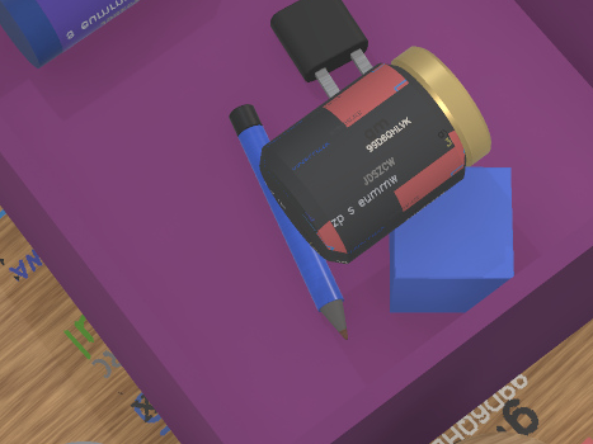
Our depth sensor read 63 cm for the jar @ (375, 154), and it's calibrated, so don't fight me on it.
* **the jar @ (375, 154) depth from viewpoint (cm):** 63
